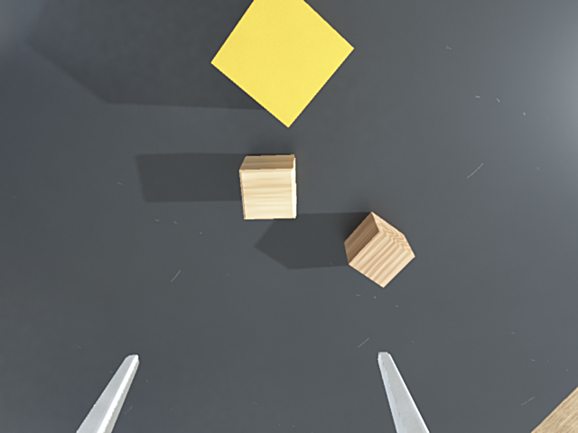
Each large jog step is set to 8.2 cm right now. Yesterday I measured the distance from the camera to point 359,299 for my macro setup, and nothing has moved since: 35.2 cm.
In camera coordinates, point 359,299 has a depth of 35.2 cm.
